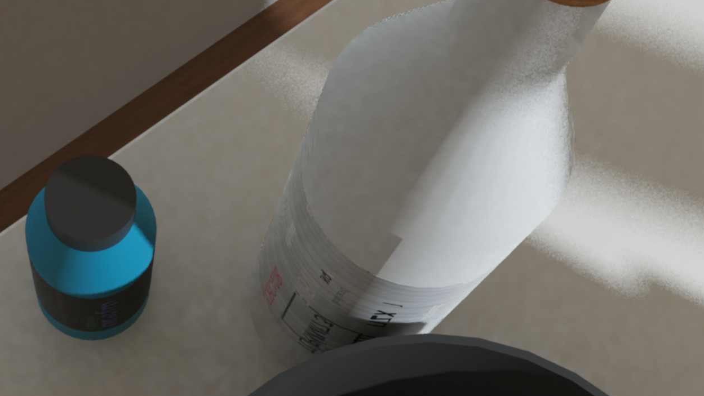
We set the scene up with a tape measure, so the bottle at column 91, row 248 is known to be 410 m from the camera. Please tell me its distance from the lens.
About 408 mm, going by the photo. Is 410 m a typo?
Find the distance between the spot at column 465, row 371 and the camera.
Its depth is about 432 mm.
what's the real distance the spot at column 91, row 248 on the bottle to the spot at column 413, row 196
Just about 134 mm.
